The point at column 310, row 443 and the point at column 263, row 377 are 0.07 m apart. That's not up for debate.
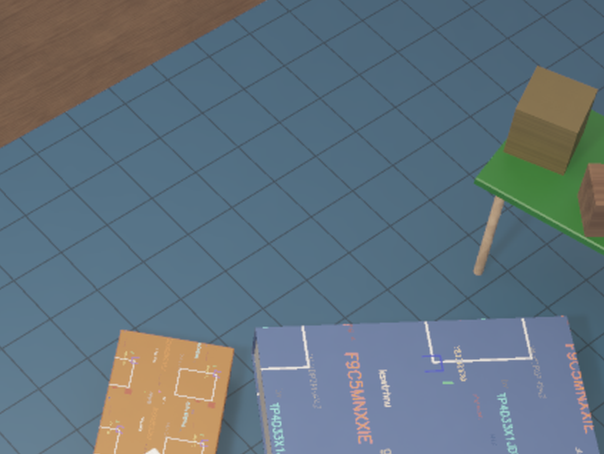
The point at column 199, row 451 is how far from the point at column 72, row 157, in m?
0.34
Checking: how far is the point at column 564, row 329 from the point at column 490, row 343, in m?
0.07
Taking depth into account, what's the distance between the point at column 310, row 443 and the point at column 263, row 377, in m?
0.07
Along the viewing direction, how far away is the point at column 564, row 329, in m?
1.68
